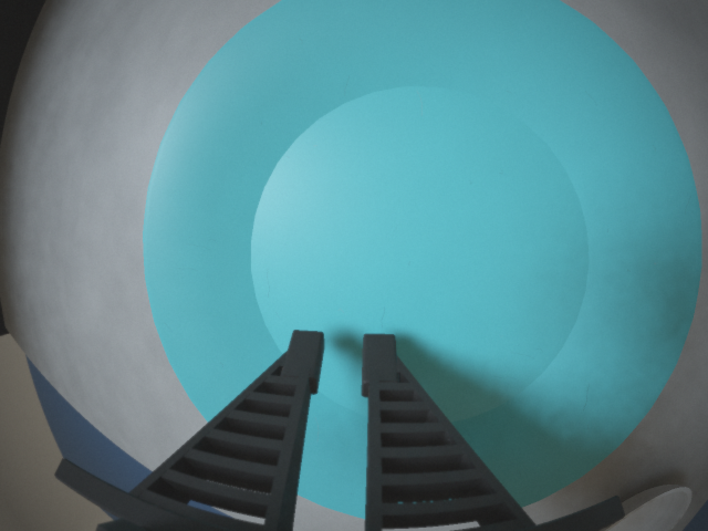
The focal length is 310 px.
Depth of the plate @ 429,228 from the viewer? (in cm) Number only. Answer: 8.9
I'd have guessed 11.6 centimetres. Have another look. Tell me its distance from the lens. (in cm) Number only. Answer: 8.9
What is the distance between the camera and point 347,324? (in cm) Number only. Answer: 9.9
